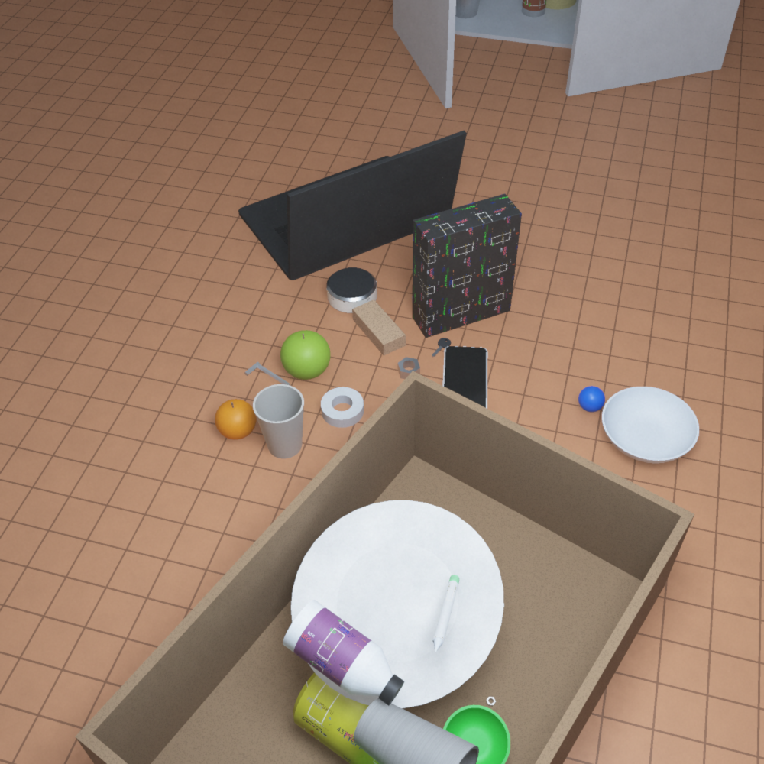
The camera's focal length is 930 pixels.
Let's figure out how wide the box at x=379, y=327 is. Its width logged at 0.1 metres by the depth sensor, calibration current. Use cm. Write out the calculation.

Real span = 10.0 cm (given)
Answer: 10.0 cm
